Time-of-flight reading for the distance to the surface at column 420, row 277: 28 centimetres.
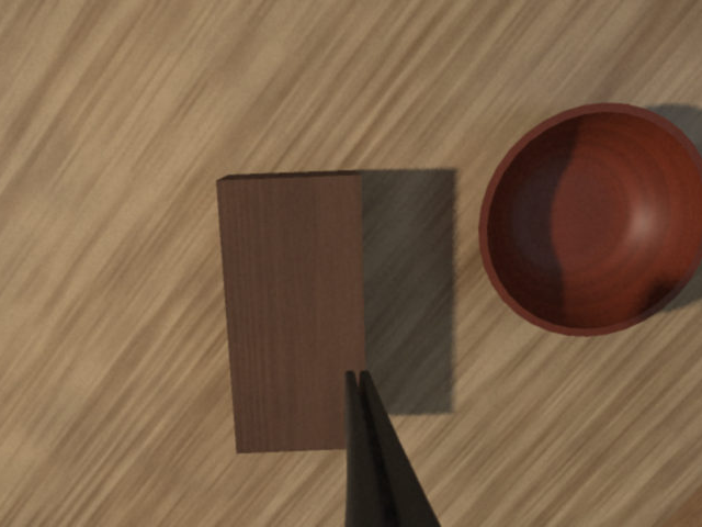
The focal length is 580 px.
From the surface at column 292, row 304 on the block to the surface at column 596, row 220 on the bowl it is 15 centimetres.
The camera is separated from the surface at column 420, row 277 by 28 centimetres.
